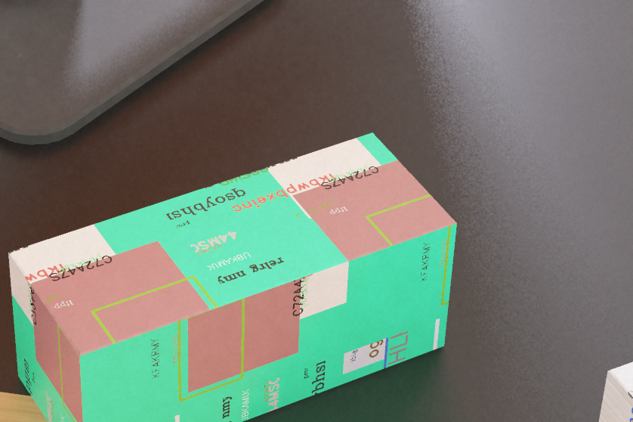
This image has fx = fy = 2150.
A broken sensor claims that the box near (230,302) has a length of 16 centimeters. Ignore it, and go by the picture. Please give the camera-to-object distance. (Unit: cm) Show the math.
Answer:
Real size ≈ 20.5 cm
Opposite edges: (19, 376), (448, 215)
Apparent size = √((448 − 19)² + (376 − 215)²) = 458 px
Distance = focal length × real size / apparent size = 2150 × 20.5 / 458 = 96.2 cm
